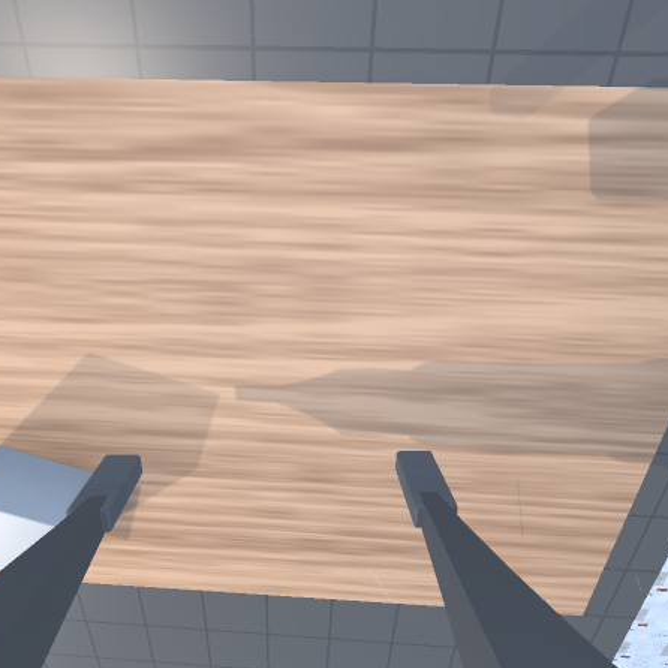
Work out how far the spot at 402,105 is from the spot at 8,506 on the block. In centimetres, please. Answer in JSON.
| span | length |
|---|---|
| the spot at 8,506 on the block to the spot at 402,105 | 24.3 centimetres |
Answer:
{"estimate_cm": 24.3}
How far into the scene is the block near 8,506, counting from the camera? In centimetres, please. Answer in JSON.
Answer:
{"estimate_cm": 20.2}
